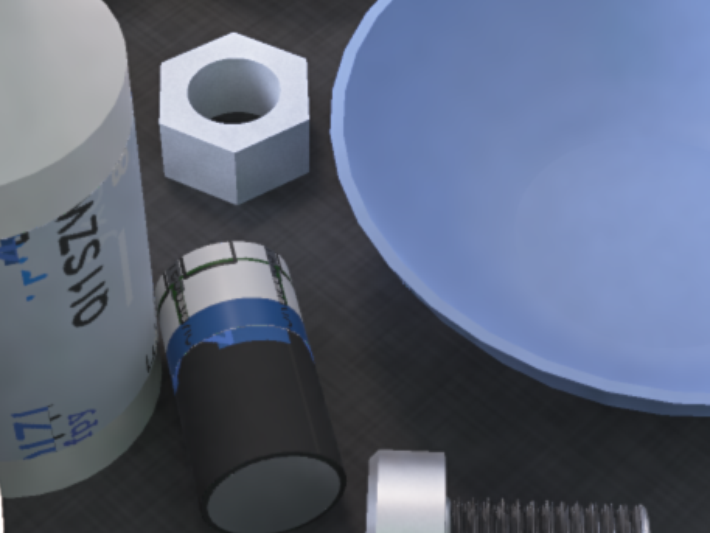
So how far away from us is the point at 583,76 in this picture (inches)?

The range from the camera to the point at 583,76 is 19.6 inches.

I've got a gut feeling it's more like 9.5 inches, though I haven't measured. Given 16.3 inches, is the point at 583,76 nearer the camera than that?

no

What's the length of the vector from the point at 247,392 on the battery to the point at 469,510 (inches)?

A string stretched from the point at 247,392 on the battery to the point at 469,510 would measure 2.1 inches.

